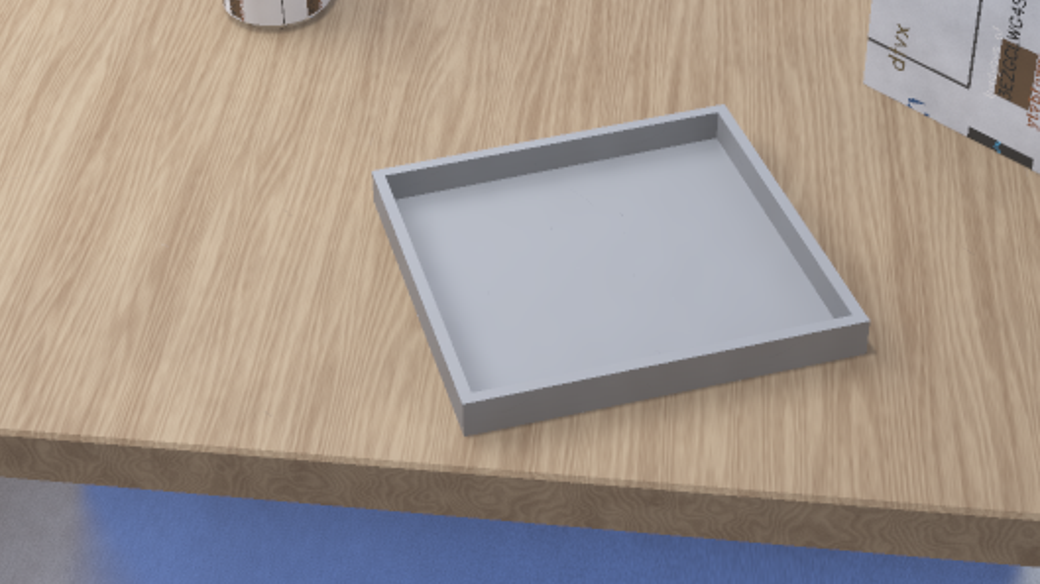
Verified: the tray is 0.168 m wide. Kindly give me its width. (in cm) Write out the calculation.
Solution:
Actual size ≈ 16.8 cm (given)
No estimate is needed, so the answer is 16.8 cm.
